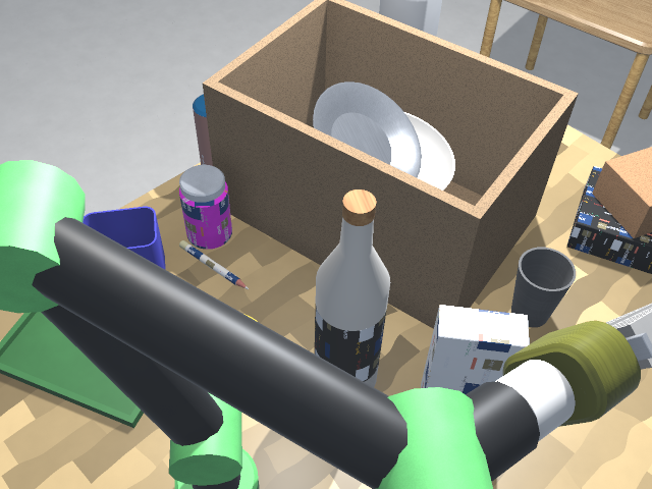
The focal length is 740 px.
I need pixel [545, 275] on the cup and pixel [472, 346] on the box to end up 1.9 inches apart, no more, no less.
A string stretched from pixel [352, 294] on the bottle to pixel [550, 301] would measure 11.7 inches.
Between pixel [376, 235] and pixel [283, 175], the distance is 5.5 inches.
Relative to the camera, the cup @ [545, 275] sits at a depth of 37 inches.
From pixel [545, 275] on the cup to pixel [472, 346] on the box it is 9.5 inches.
